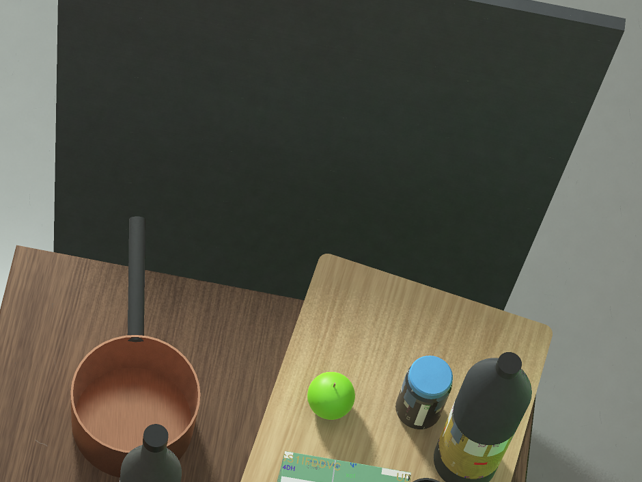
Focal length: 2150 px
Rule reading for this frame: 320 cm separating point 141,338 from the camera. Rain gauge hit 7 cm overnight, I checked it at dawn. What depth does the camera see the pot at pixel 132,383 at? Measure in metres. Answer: 3.27 m
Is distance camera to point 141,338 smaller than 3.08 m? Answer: No
